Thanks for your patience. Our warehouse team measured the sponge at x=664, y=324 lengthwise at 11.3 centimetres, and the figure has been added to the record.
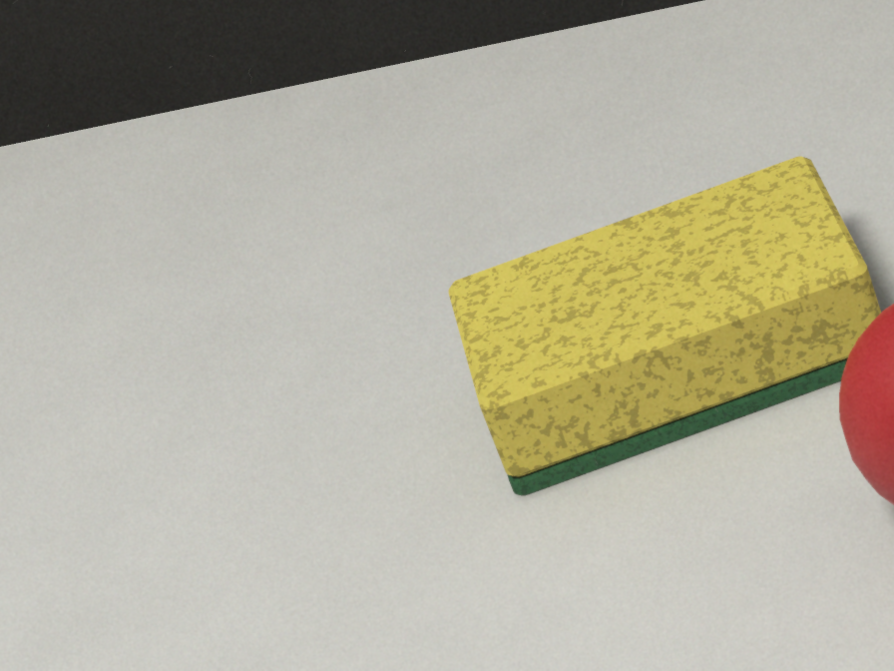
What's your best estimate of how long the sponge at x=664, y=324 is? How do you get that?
Actual span ≈ 11.3 cm (from the question)
There's nothing to calculate: the length is 11.3 cm.
